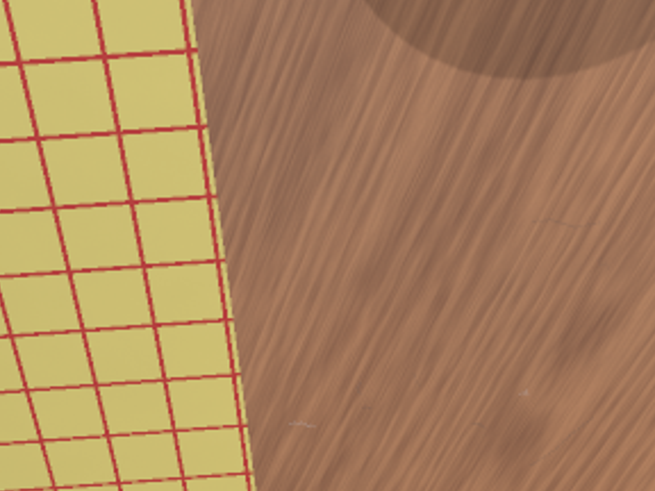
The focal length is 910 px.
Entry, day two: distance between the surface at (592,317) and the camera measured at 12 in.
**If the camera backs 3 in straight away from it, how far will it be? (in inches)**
15 in

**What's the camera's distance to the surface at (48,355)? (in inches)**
11.9 in

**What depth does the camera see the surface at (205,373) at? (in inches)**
12.2 in

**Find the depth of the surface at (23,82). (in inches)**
9.8 in

